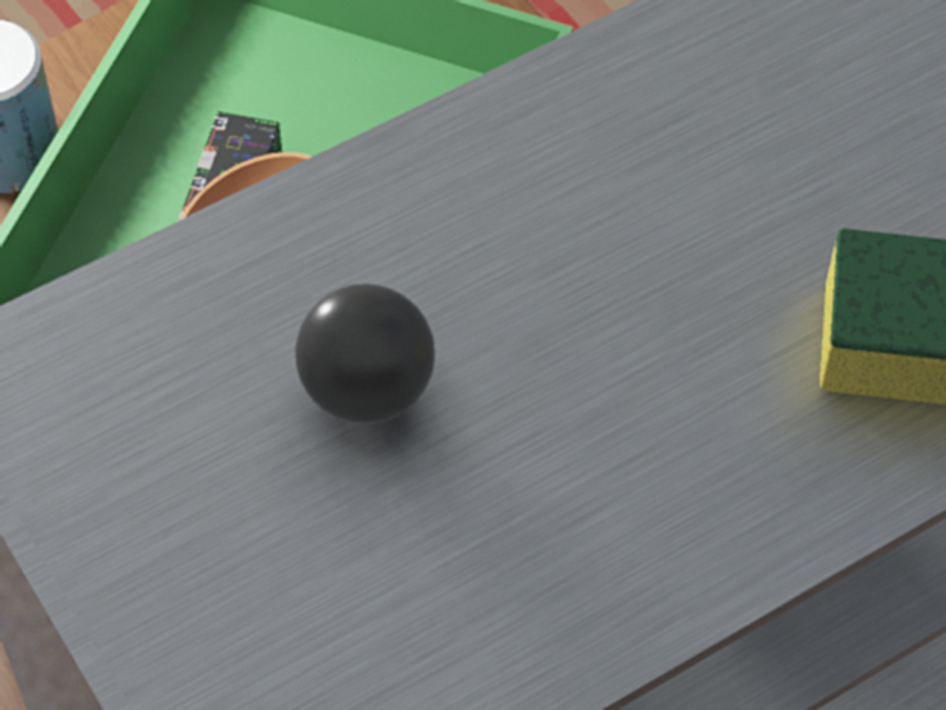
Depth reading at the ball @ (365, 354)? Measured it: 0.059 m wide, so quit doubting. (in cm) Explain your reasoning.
Actual span = 5.9 cm, as given
Endpoints: (304, 322), (426, 384)
Span in pixels = sqrt((426 - 304)**2 + (384 - 322)**2) = 137 px
Focal length ~ 2380 px
Distance = focal length * actual span / span in pixels = 2380 * 5.9 / 137 = 102.5 cm
